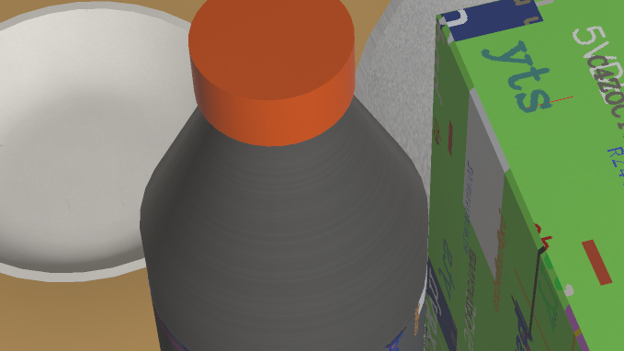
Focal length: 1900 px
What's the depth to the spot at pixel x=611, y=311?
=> 260 millimetres
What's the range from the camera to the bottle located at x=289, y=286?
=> 362 millimetres
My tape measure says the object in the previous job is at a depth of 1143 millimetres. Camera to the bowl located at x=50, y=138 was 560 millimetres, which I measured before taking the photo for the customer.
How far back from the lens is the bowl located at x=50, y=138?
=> 560 millimetres
